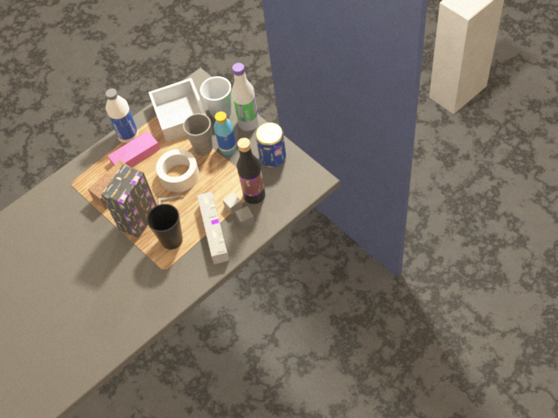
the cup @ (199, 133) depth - 2.2 metres
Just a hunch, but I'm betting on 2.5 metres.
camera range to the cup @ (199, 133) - 2.2 metres
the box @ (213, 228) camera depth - 2.02 metres
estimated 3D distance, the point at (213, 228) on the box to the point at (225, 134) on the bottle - 0.27 metres
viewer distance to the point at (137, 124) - 2.28 metres
